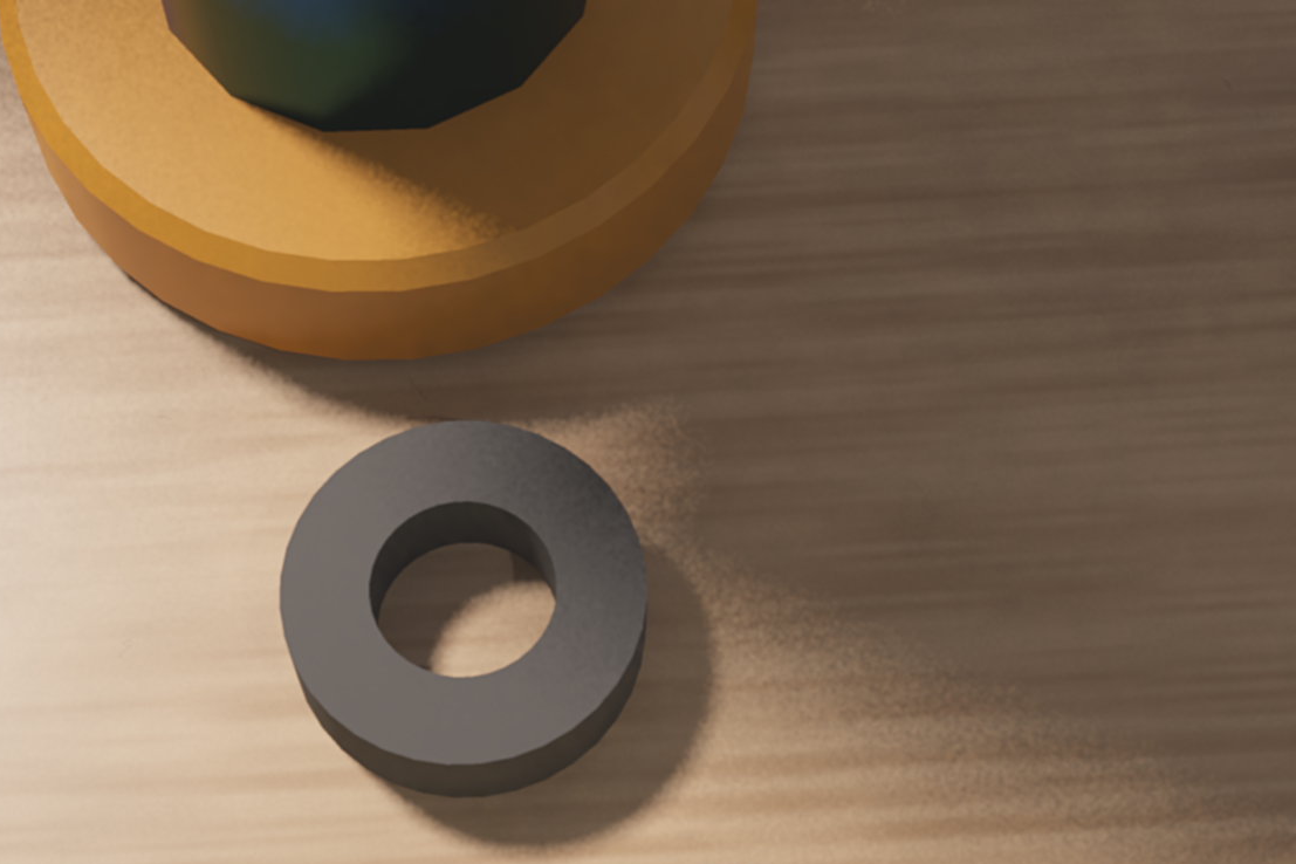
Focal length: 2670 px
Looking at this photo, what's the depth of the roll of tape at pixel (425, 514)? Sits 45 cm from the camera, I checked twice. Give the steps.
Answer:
Depth: about 45.0 cm (from the question)
Answer: 45.0 cm
